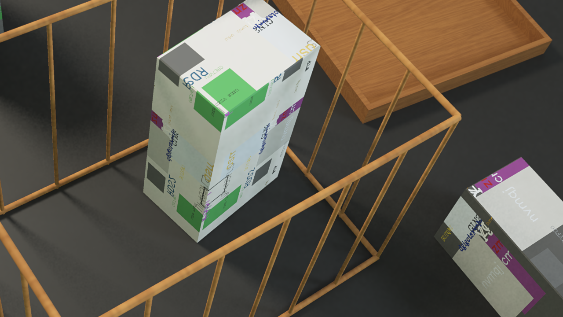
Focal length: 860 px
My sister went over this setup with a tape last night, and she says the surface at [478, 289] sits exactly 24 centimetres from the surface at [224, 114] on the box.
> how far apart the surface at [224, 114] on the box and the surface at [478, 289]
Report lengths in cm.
24 centimeters
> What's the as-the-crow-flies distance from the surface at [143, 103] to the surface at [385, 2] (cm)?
approx. 23.6 centimeters
